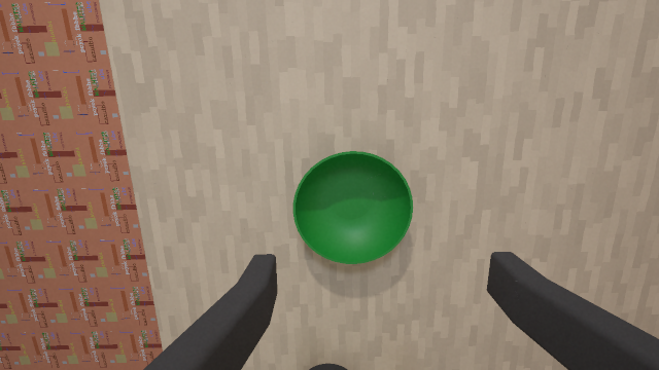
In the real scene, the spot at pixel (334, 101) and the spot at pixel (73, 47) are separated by 1.334 m, point to point.
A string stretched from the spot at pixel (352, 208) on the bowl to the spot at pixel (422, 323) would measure 0.212 m.
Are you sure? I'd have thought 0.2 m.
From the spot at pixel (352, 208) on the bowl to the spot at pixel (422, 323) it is 0.212 m.
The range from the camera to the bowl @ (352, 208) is 0.48 m.
